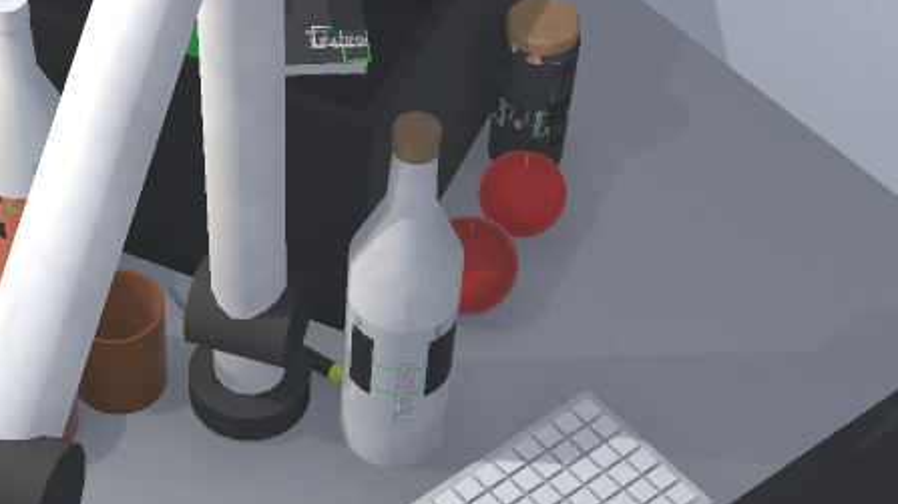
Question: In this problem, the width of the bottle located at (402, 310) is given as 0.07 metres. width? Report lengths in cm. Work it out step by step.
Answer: Physical size: about 7.0 cm (your figure)
No estimate is needed, so the answer is 7.0 cm.
